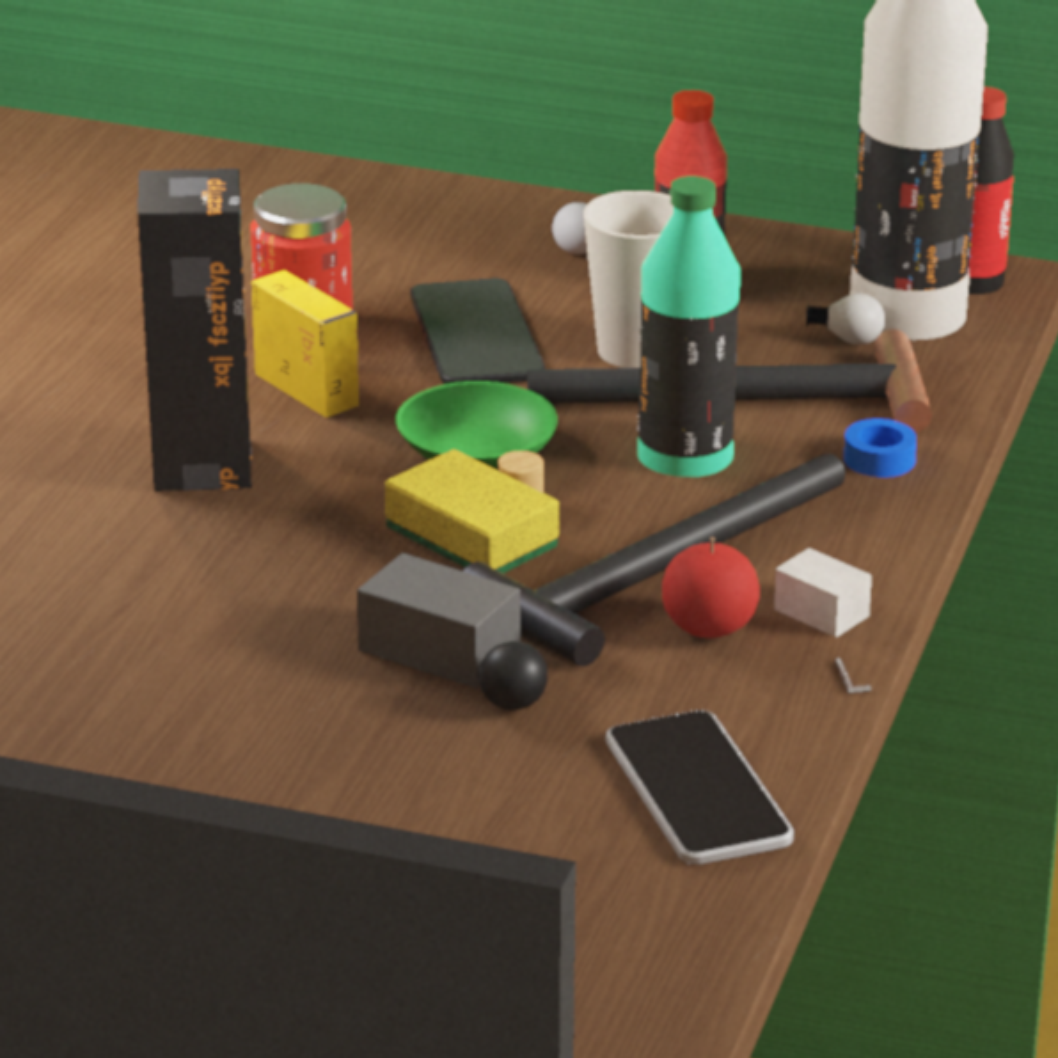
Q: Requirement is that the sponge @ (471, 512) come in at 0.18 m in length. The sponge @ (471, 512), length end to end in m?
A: about 0.11 m
